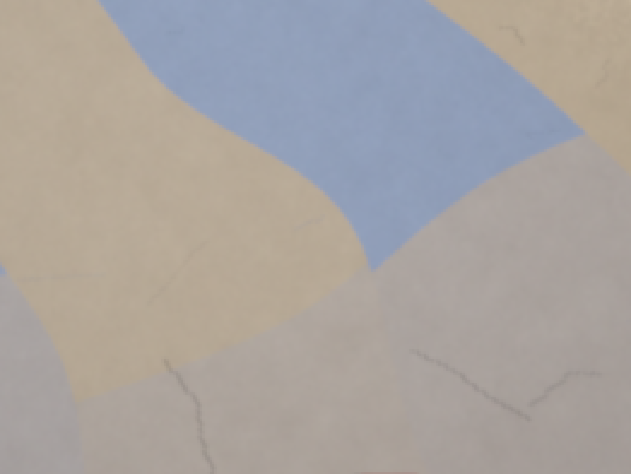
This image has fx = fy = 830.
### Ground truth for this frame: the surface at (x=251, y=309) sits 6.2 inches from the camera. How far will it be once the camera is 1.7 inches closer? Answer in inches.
4.5 inches.

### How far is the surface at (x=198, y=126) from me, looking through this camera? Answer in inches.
7.2 inches.

